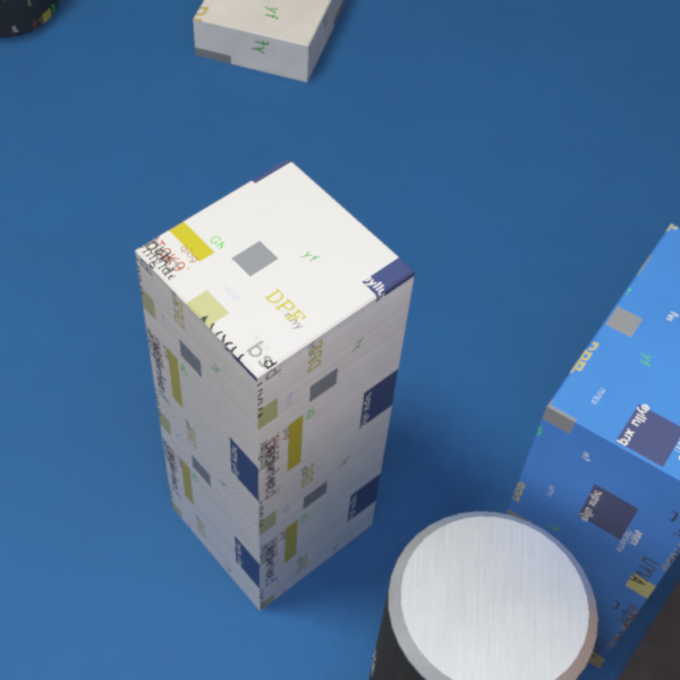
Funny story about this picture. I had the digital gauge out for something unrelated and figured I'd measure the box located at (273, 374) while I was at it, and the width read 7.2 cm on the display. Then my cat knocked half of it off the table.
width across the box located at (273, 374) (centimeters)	7.2
